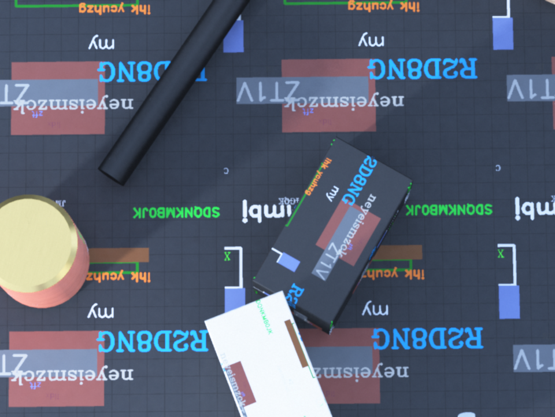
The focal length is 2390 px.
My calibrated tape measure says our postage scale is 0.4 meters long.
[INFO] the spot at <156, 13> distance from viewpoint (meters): 1.9
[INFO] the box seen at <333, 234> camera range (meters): 1.8
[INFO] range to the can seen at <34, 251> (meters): 1.8
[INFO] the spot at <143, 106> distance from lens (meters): 1.9
